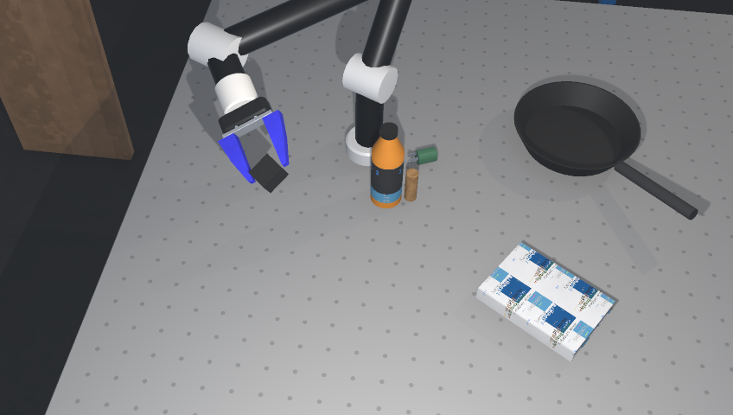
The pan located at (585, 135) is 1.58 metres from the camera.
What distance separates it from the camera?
1.58 metres.
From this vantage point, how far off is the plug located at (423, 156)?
1.51 metres.
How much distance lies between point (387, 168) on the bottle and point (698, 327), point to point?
0.57 metres.
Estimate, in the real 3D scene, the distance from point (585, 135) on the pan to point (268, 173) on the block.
0.69 metres.
